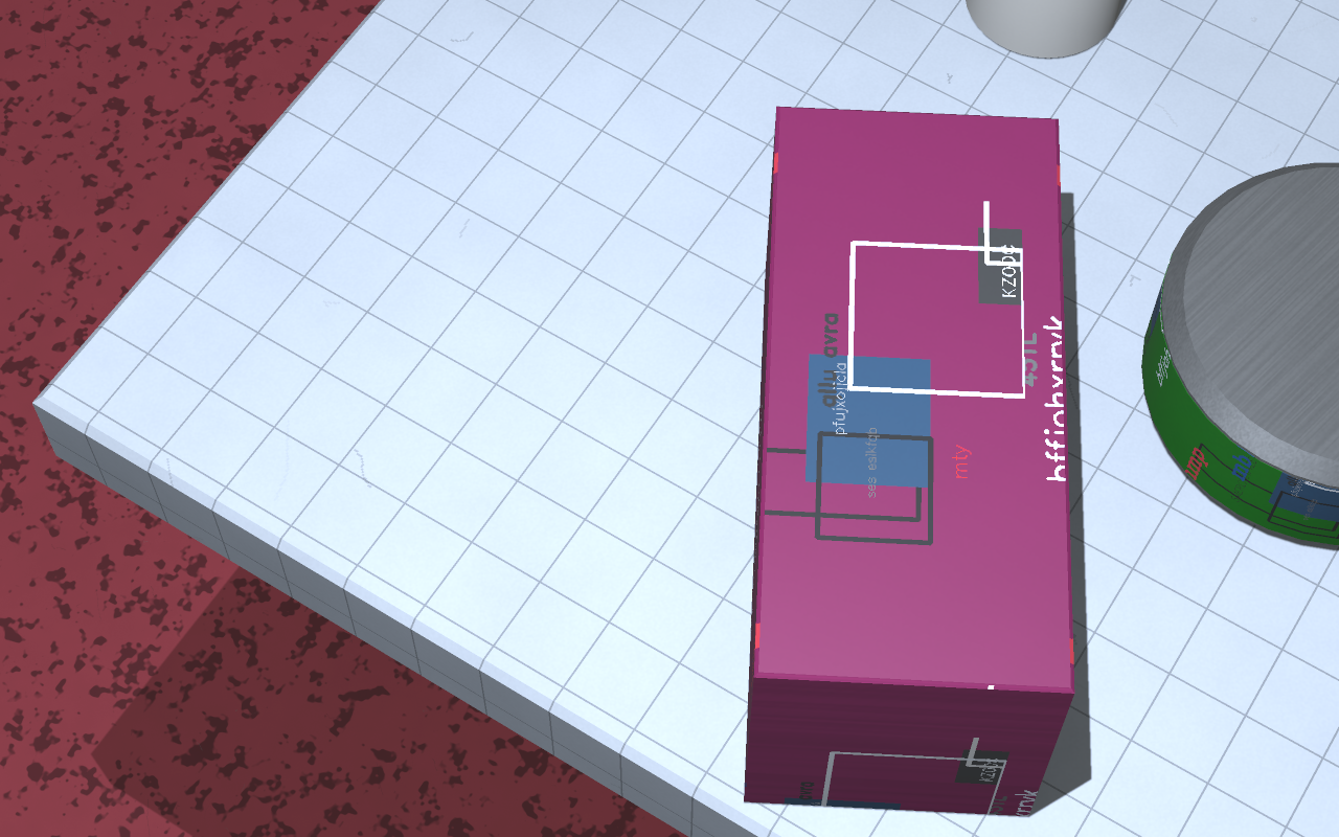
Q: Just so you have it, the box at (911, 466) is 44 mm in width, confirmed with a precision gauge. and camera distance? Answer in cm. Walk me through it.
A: True size = 4.4 cm (as stated)
Edges: (757, 455), (1067, 467)
Size in pixels = √((1067 − 757)² + (467 − 455)²) = 310 px
Focal length ≈ 2490 px
Distance from the camera = focal length × true size / size in pixels = 2490 × 4.4 / 310 = 35.3 cm
